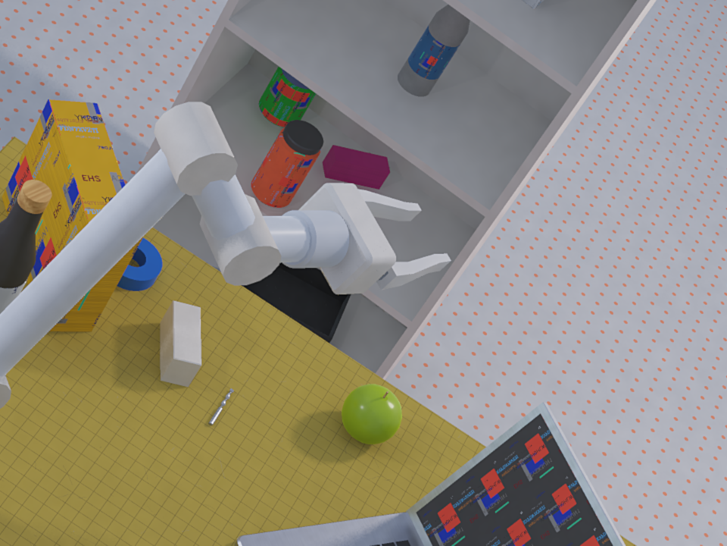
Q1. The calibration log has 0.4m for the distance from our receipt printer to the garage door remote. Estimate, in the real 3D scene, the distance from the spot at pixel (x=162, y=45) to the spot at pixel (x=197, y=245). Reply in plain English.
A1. From the spot at pixel (x=162, y=45) to the spot at pixel (x=197, y=245) it is 0.54m.

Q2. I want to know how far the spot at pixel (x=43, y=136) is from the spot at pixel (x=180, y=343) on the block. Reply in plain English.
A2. The direct distance between the spot at pixel (x=180, y=343) on the block and the spot at pixel (x=43, y=136) works out to 0.27m.

